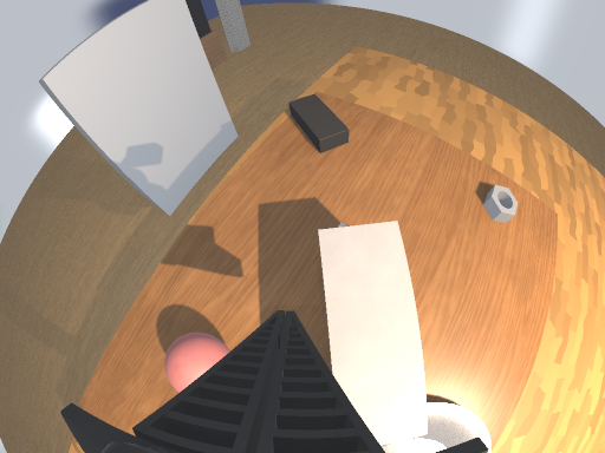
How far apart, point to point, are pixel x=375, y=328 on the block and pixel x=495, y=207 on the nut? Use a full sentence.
The direct distance between pixel x=375, y=328 on the block and pixel x=495, y=207 on the nut works out to 21.8 cm.

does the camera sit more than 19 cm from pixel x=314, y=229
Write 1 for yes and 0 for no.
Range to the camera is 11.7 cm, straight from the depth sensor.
0

